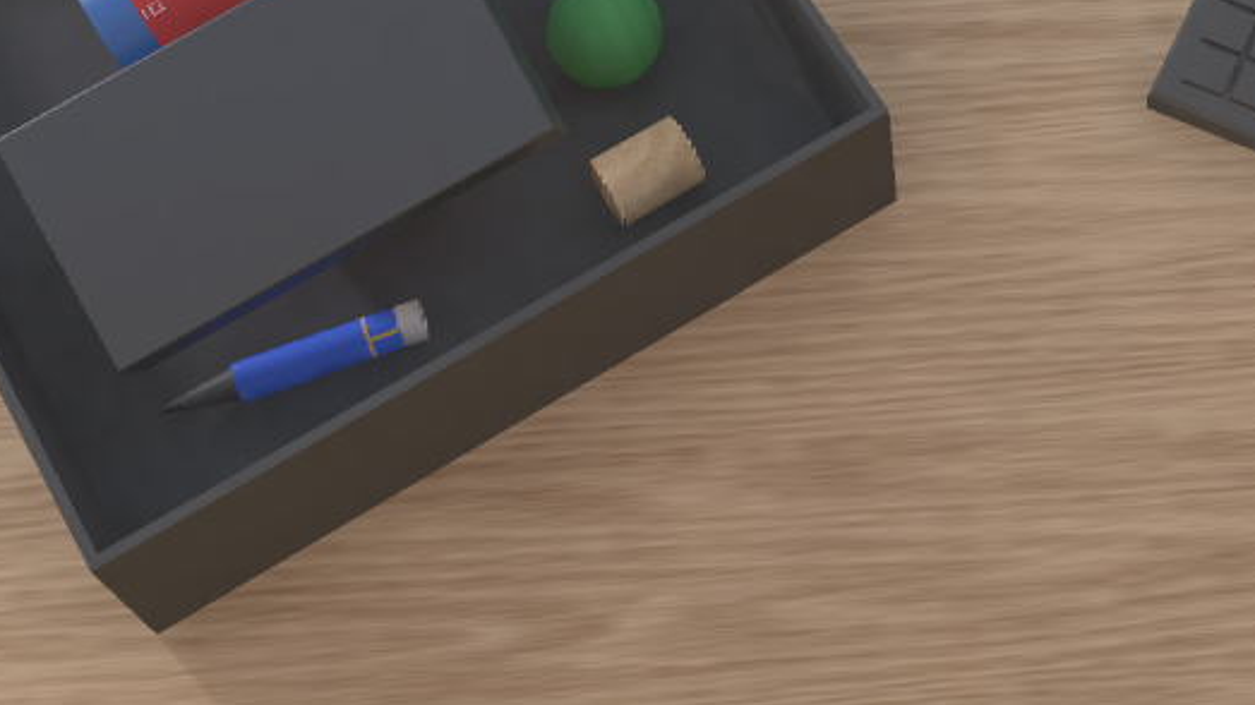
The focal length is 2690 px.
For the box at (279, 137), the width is 9 centimetres.
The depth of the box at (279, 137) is 89 centimetres.
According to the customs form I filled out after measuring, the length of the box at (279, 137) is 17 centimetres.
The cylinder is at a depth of 98 centimetres.
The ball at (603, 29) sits 99 centimetres from the camera.
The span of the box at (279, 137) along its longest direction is 17 centimetres.
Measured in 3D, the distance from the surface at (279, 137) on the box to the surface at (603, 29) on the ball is 14 centimetres.
